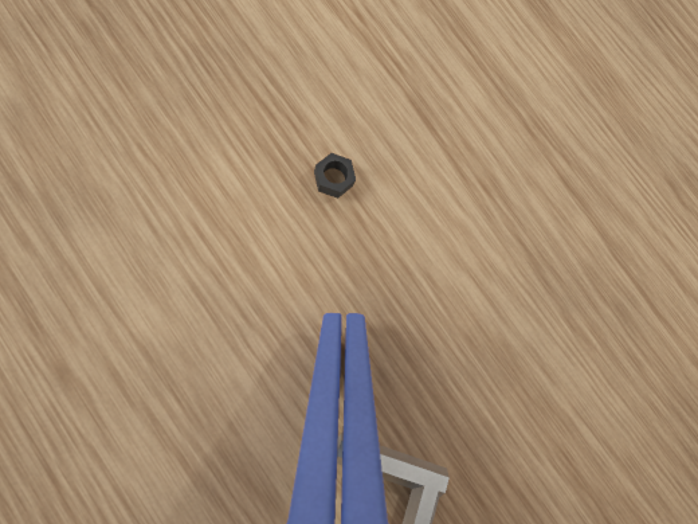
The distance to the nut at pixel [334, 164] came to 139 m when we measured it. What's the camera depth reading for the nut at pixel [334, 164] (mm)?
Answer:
139 m can't be right. It looks like about 139 millimeters.
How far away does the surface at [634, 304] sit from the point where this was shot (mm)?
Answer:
Around 146 millimeters.
